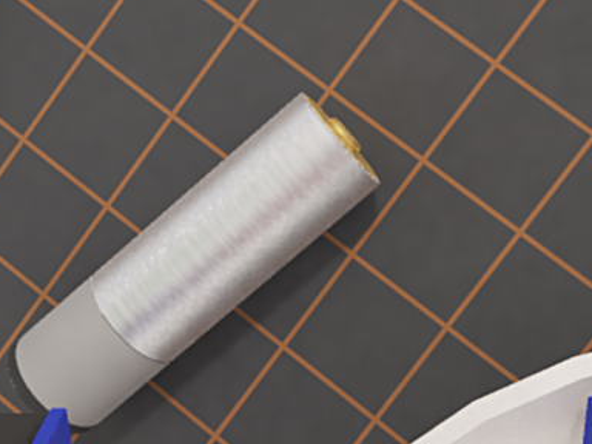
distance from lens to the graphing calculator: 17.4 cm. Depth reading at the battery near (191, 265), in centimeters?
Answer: 12.8
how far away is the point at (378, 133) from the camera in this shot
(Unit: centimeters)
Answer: 14.2
